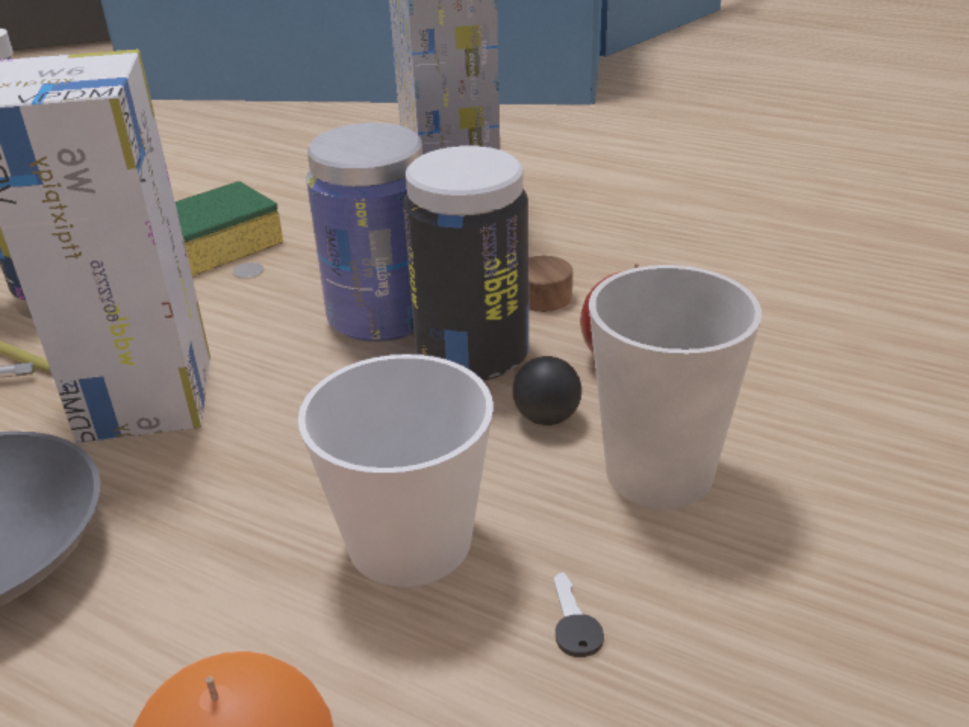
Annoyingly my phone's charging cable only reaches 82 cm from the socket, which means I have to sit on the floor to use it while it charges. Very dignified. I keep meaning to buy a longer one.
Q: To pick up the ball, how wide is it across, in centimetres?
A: 3.8 cm
